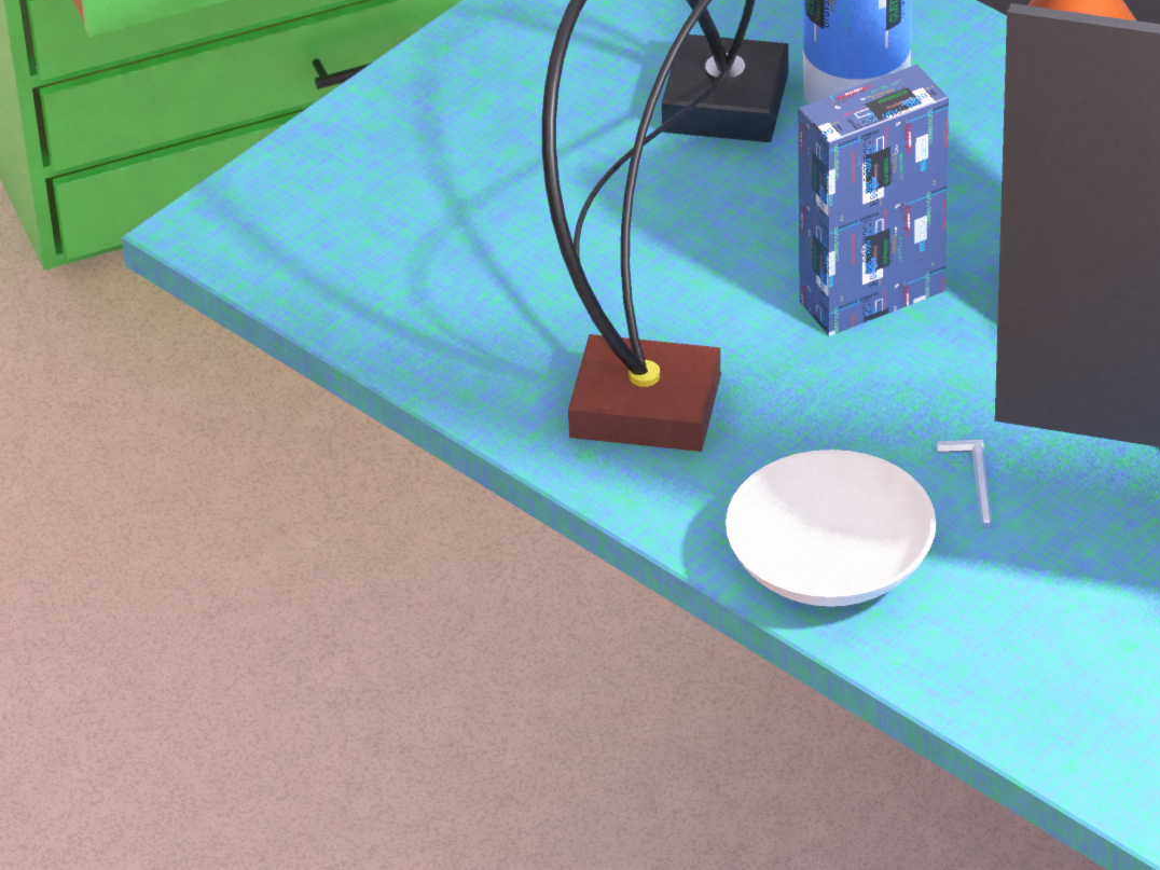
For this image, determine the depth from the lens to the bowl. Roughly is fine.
About 3.2 m.
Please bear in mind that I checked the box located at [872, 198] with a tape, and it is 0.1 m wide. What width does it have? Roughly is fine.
0.1 m.
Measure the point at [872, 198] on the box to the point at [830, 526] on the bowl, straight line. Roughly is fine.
About 0.2 m.
